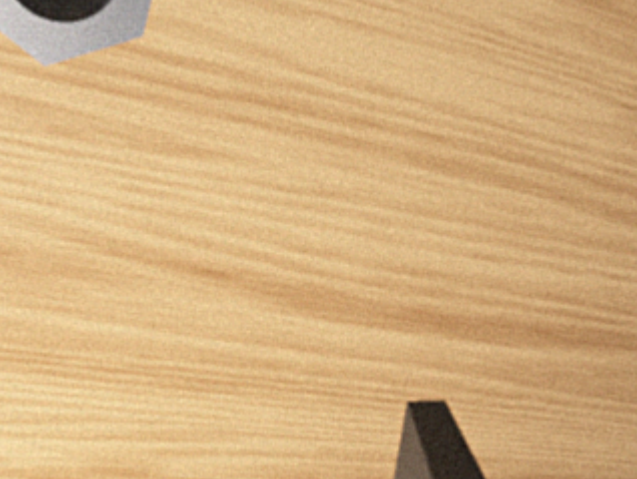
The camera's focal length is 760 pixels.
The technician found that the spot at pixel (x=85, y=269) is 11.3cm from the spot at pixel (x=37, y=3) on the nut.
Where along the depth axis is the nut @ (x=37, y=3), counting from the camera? Roughly 20.7cm
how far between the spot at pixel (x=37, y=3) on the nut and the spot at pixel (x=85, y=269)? 11.3cm
